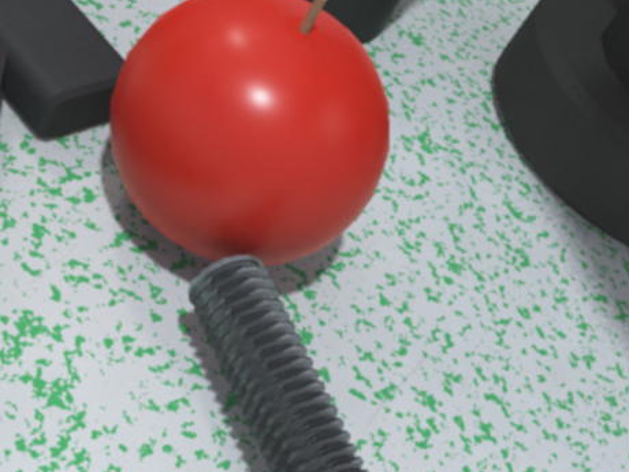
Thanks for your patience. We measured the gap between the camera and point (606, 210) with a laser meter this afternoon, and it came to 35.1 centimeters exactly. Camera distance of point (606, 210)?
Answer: 35.1 centimeters
